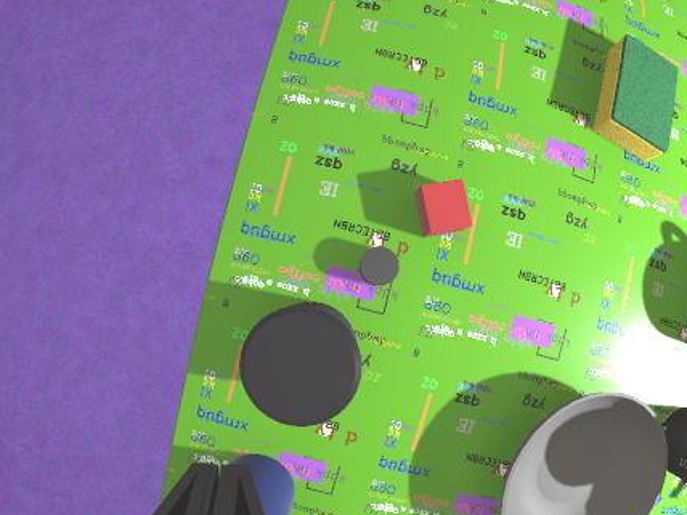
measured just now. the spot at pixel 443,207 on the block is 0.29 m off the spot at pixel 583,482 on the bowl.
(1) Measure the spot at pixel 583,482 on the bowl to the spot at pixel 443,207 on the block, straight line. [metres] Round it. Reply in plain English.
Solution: 0.29 m, going by the figure you gave.
